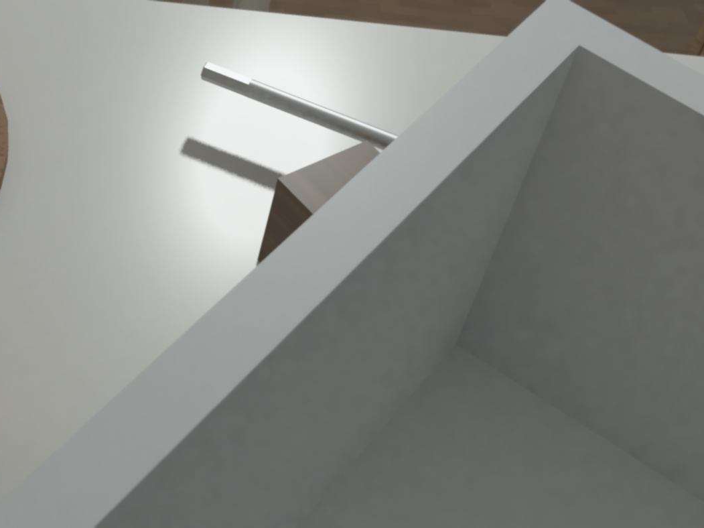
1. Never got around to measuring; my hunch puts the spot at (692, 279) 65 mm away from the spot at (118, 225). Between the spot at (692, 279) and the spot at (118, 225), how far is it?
Close to 110 mm.
